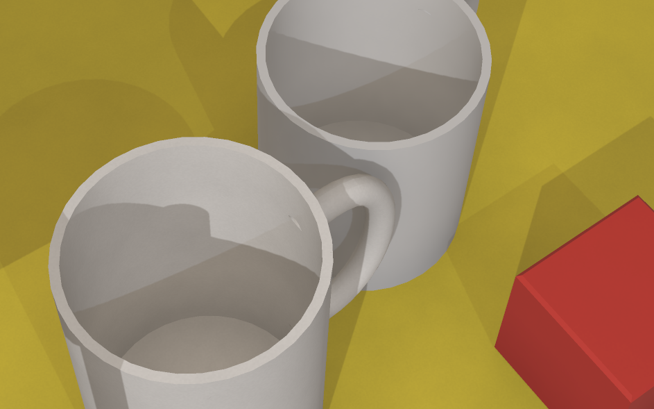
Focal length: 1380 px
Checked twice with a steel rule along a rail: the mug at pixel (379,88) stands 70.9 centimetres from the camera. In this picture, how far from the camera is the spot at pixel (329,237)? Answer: Around 52.5 centimetres
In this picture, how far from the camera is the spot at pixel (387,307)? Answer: Around 68.2 centimetres
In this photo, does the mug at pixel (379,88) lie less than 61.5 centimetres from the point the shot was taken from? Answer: No
